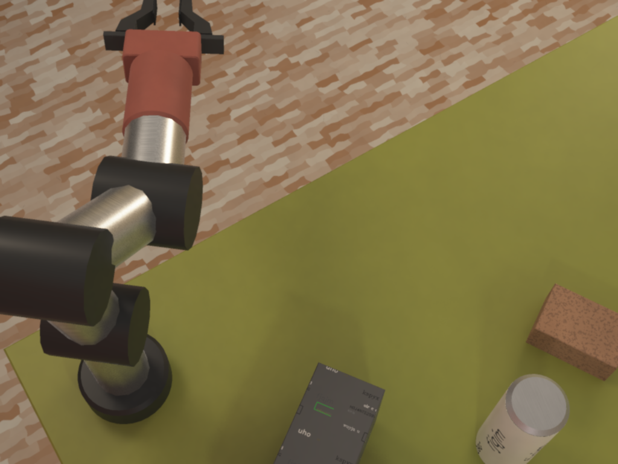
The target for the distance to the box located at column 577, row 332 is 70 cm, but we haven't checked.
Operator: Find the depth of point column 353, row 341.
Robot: 84.3 cm
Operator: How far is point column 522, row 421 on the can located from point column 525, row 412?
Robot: 0.8 cm
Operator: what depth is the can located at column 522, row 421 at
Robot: 66.8 cm
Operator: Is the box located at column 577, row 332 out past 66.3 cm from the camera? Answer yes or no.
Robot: yes
